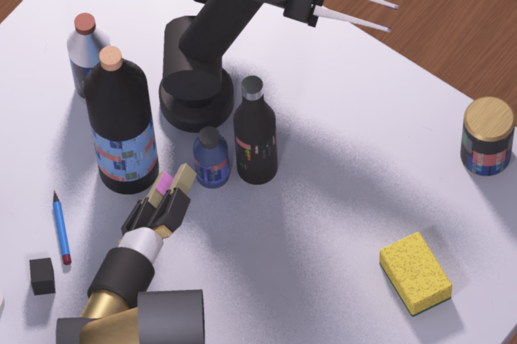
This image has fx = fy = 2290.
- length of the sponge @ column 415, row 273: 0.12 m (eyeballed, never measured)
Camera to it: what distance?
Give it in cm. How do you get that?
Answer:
Actual size: about 10.7 cm
Opposite edges: (396, 242), (435, 306)
Apparent size = sqrt((435 - 396)^2 + (306 - 242)^2) = 75 px
Distance from the camera = focal length * actual size / apparent size = 2290 * 10.7 / 75 = 326.7 cm
